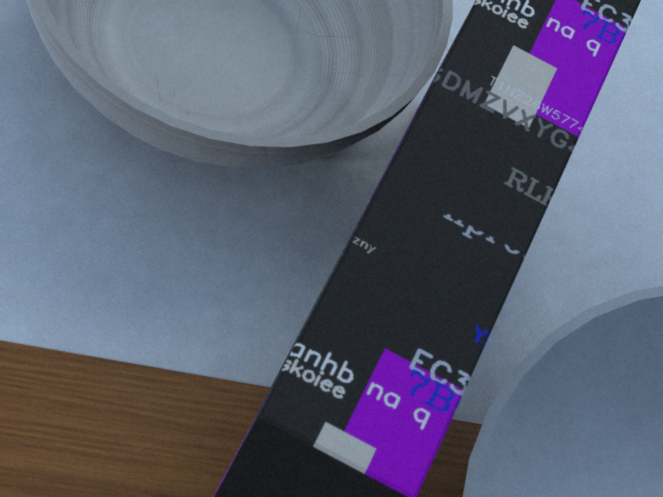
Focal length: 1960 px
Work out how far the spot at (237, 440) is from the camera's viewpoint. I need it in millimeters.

That's 527 mm.

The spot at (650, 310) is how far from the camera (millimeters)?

Looks like 541 mm.

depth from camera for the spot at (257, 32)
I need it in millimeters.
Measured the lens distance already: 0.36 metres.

It's 360 mm away.

